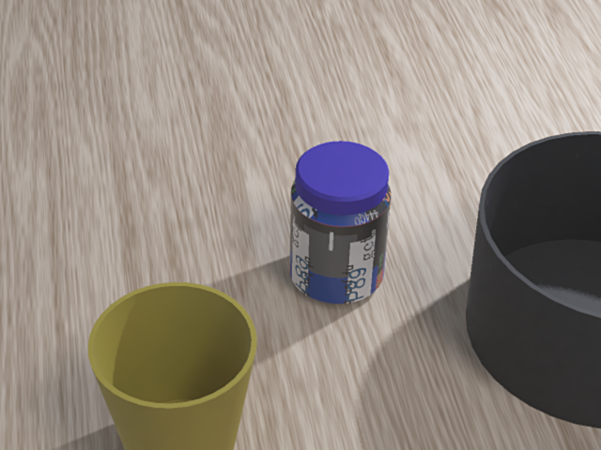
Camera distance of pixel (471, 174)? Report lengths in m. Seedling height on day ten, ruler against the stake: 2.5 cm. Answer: 0.891 meters.
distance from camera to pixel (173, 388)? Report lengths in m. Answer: 0.719 meters.
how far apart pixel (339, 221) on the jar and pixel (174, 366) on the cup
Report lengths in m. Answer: 0.133 meters.
